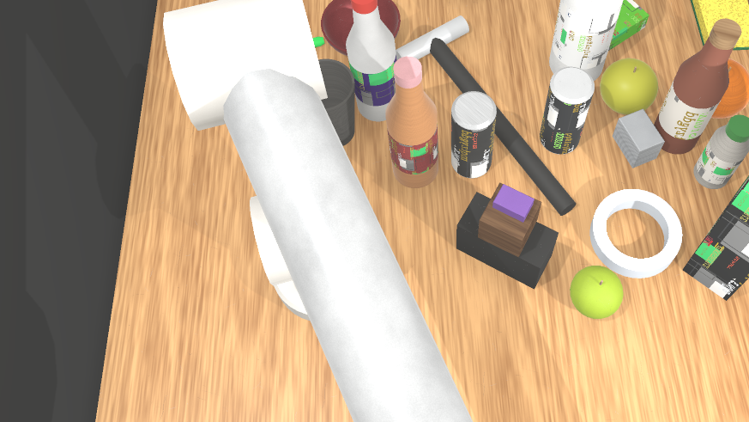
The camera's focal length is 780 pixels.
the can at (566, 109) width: 0.051 metres.
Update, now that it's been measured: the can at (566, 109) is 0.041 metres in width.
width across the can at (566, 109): 0.041 metres.
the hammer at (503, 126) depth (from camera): 0.83 metres.
